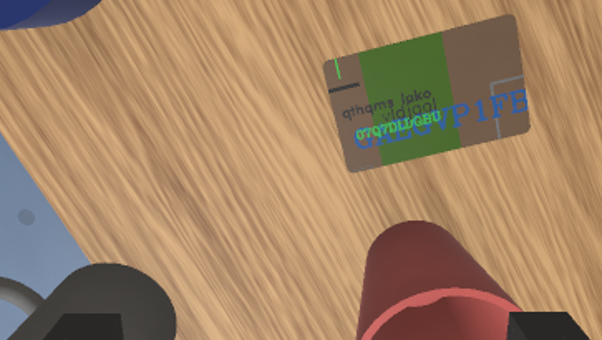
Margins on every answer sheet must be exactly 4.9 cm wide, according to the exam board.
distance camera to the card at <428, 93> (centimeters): 25.5
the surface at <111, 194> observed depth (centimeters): 27.8
